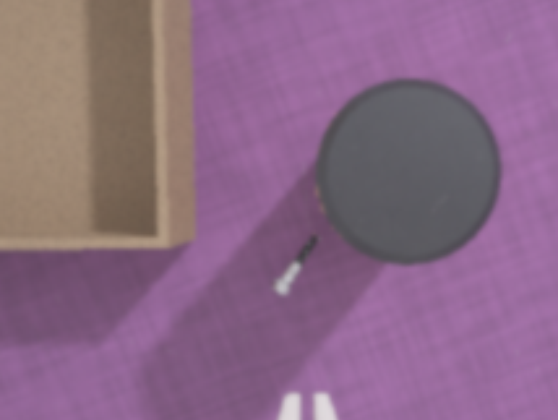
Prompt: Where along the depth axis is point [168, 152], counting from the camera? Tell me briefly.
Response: About 280 mm from the camera.

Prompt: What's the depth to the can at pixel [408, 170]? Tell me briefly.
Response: About 210 mm from the camera.

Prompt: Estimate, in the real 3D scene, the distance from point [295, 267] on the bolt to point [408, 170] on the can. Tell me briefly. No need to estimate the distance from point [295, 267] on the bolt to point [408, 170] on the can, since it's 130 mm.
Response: 130 mm

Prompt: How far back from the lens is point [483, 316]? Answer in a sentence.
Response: The camera is 327 mm from point [483, 316].

